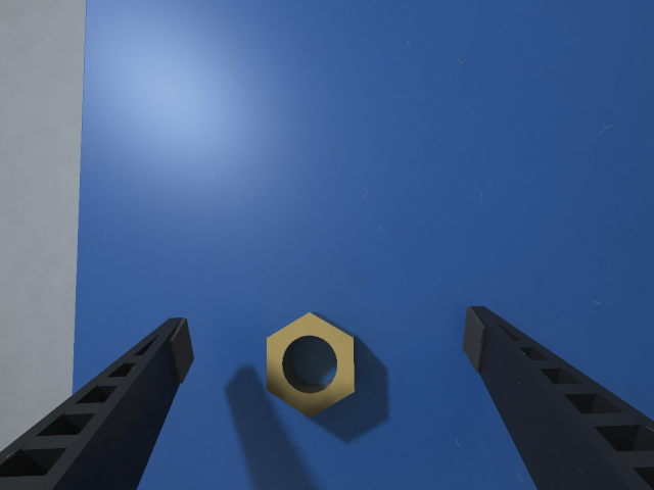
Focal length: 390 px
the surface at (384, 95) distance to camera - 17.3 cm
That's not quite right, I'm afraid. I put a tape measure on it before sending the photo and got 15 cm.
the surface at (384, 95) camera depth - 15 cm
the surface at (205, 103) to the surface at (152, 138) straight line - 2.6 cm
